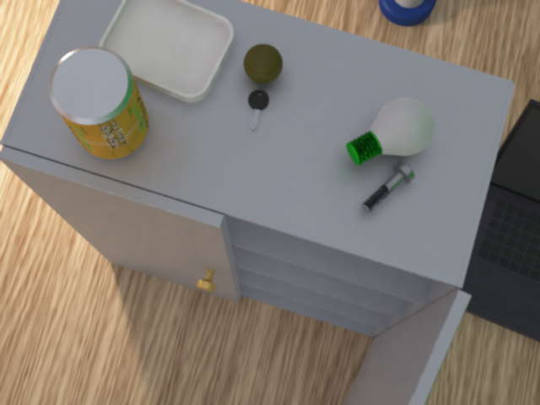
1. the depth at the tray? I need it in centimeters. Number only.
83.1
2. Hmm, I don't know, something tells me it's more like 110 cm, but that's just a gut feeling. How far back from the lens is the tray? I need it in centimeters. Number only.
83.1
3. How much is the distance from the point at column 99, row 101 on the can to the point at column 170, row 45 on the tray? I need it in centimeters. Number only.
15.6
